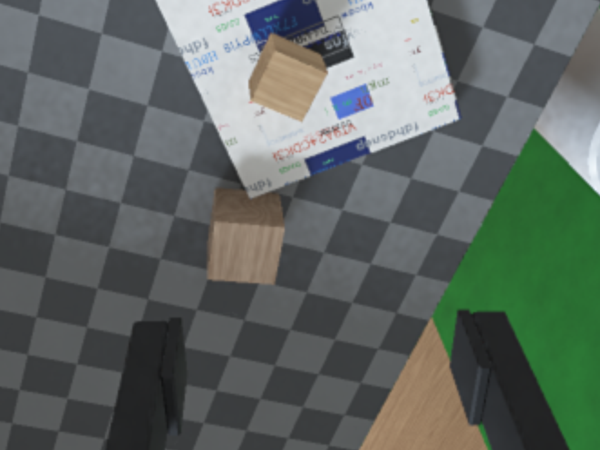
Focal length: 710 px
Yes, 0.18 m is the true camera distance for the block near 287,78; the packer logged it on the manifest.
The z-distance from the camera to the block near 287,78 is 0.18 m.
